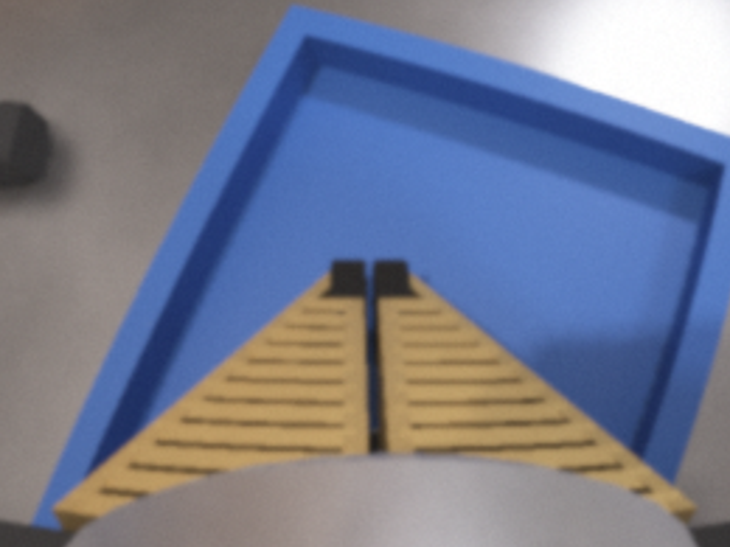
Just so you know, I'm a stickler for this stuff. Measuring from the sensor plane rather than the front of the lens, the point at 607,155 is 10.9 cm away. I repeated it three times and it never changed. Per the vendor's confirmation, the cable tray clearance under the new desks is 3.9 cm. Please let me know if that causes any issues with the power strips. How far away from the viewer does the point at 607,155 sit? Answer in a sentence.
The stated value is 10.9 cm.

